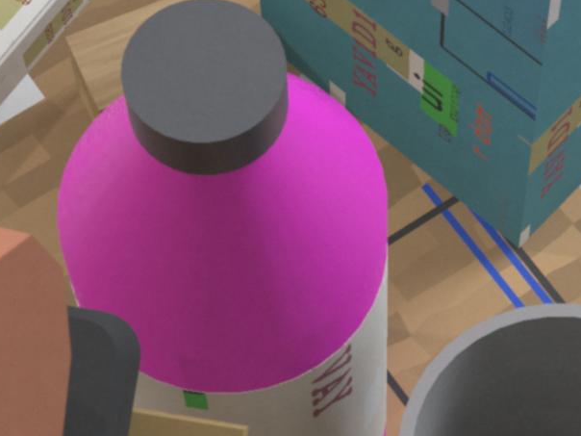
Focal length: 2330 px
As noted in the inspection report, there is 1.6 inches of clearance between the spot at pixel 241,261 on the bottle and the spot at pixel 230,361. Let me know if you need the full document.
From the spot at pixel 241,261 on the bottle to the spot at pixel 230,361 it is 1.6 inches.
